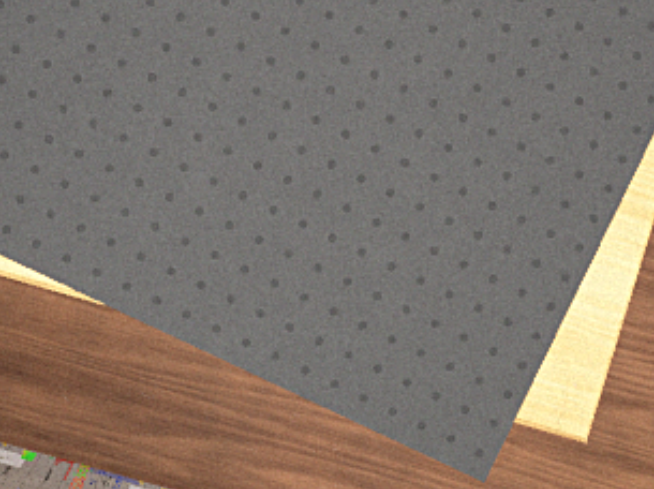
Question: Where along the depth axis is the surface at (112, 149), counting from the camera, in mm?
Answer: Somewhere near 281 mm.

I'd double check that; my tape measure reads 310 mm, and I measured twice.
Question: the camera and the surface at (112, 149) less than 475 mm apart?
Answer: yes

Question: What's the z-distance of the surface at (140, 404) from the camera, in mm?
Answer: It's 1262 mm away.

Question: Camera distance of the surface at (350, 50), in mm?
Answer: That's 322 mm.

